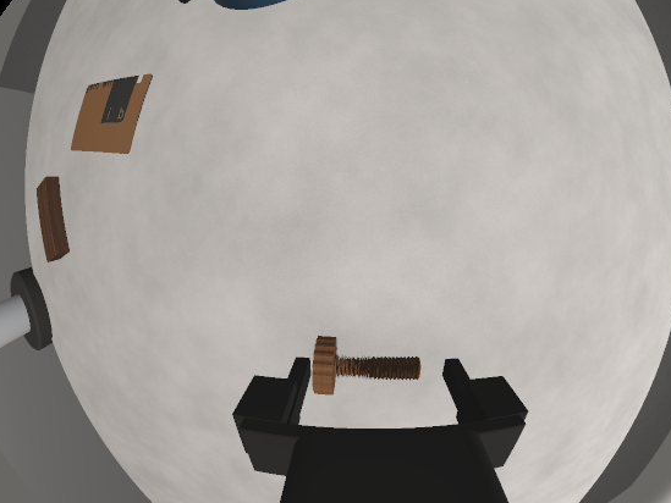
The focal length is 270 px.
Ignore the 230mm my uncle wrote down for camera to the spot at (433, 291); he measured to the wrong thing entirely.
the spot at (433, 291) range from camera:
127mm
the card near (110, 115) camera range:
126mm
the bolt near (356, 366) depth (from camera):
119mm
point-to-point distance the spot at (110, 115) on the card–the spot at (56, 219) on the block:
95mm
